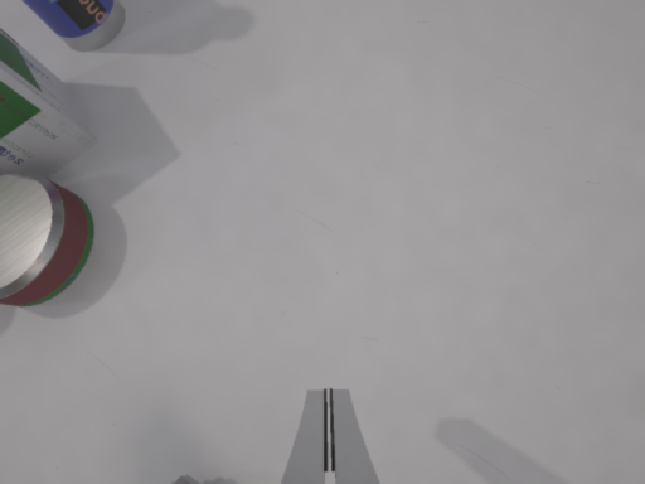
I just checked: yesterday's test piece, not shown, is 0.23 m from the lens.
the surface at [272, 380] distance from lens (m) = 0.22
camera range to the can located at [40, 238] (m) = 0.23
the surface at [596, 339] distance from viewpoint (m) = 0.2
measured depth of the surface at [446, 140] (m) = 0.25
